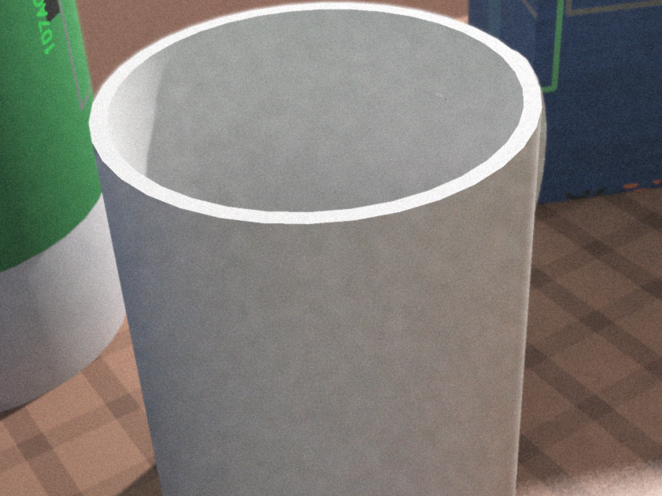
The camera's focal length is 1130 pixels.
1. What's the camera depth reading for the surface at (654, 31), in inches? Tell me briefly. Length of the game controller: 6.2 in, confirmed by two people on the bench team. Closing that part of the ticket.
The camera sees the surface at (654, 31) at a depth of 12.4 in.
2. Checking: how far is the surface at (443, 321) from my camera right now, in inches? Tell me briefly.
The surface at (443, 321) is at a depth of 7.3 in.
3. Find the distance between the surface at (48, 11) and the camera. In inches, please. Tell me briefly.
The distance from the camera to the surface at (48, 11) is 9.8 in.
